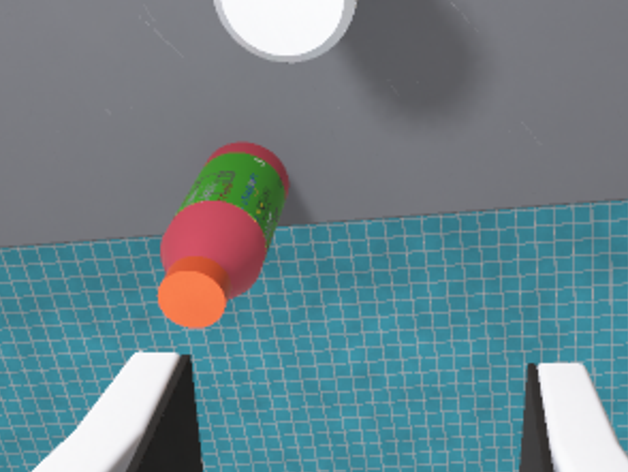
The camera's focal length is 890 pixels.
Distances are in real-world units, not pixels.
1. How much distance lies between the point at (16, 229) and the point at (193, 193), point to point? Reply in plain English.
Straight-line distance, the point at (16, 229) to the point at (193, 193): 0.147 m.
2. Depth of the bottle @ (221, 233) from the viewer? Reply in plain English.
The bottle @ (221, 233) is at a depth of 0.422 m.
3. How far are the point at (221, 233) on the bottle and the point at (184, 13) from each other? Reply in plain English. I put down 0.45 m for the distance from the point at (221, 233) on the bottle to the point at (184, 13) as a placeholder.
Going straight from the point at (221, 233) on the bottle to the point at (184, 13) covers 0.128 m.
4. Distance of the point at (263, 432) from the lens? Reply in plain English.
The distance from the camera to the point at (263, 432) is 1.718 m.
